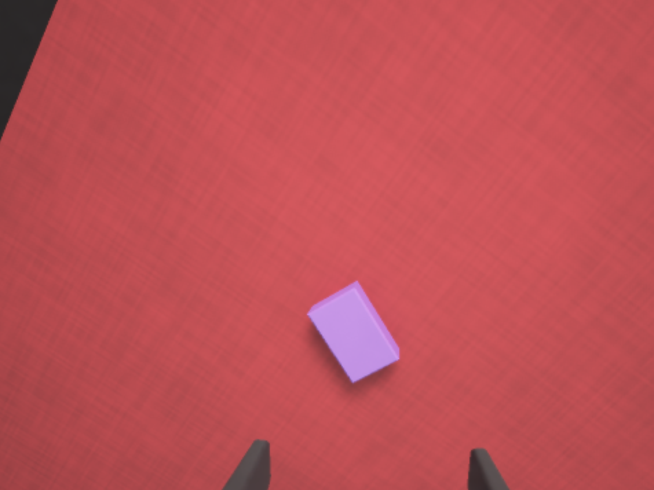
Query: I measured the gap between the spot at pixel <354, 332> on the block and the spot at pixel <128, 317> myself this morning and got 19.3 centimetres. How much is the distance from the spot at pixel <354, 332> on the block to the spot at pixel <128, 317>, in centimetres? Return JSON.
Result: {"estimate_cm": 19.3}
